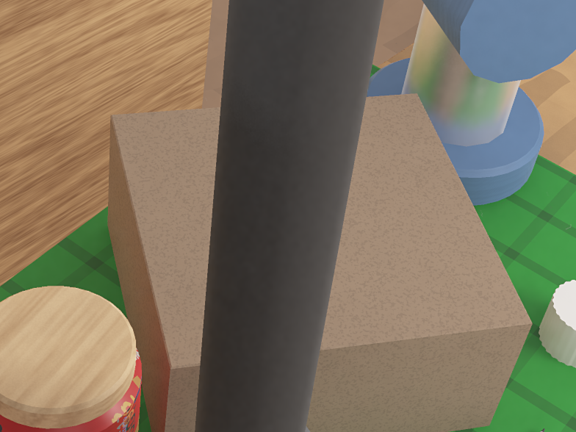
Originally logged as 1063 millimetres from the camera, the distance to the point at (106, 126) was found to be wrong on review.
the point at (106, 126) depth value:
1316 millimetres.
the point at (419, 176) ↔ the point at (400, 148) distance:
26 millimetres.
